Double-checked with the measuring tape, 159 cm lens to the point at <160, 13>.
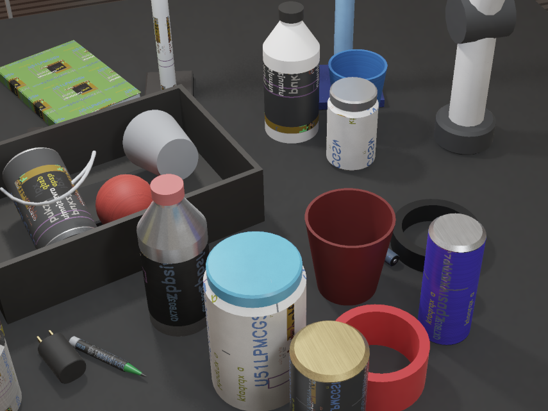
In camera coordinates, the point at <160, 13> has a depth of 159 cm.
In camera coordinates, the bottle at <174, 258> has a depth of 118 cm.
